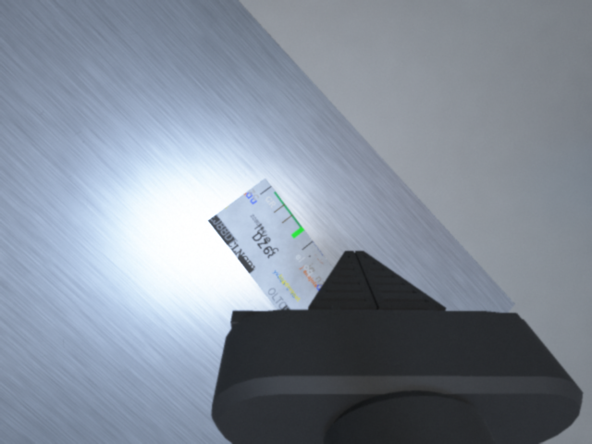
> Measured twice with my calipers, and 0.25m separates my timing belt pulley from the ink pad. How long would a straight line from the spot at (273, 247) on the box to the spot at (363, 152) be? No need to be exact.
0.26m
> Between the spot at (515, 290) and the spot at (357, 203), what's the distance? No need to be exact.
1.32m
